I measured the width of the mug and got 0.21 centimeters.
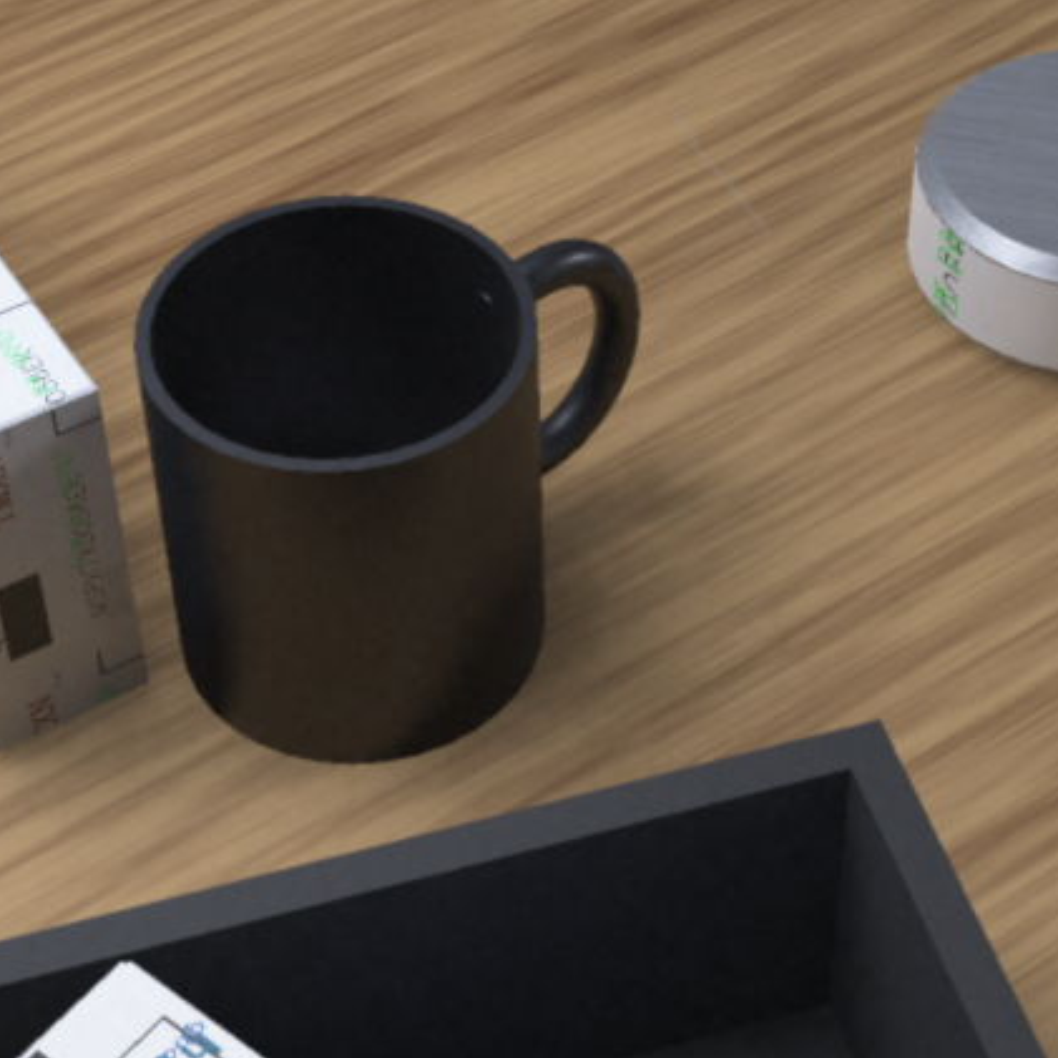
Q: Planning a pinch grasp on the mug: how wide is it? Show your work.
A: 0.21 centimeters can't be right, so I'll go by the picture.
Depth ≈ 59.4 cm
Endpoints: (149, 436), (540, 519)
Apparent span = √((540 - 149)² + (519 - 436)²) = 400 px
Focal length ≈ 3050 px
Physical span = depth × apparent span / focal length = 59.4 × 400 / 3050 = 7.8 cm
